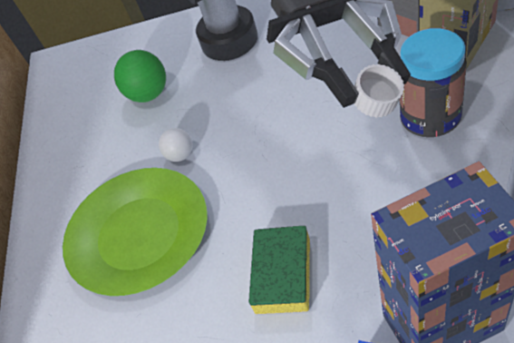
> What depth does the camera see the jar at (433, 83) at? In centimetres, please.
59.1
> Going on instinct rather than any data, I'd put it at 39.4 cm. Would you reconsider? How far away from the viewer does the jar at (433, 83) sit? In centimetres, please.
59.1
